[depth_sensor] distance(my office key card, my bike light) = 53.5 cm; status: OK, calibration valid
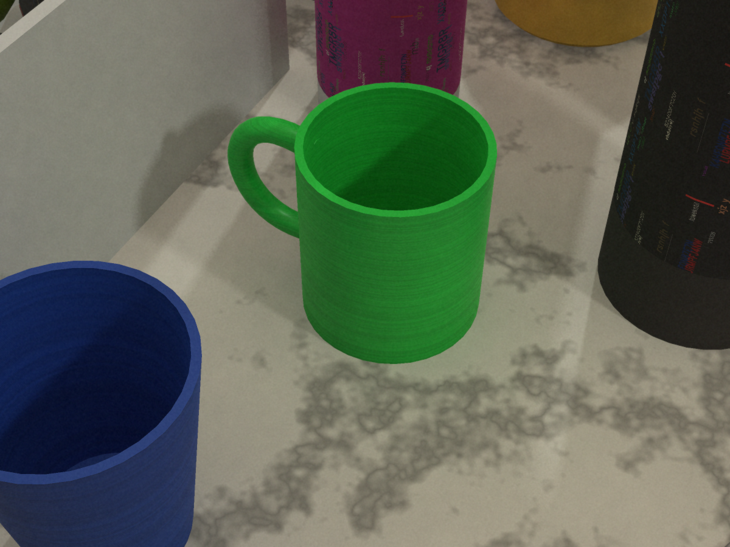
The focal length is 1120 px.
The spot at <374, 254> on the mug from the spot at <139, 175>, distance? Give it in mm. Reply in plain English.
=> About 126 millimetres, straight-line.
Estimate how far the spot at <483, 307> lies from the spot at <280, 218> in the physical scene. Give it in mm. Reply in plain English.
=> About 88 millimetres, straight-line.
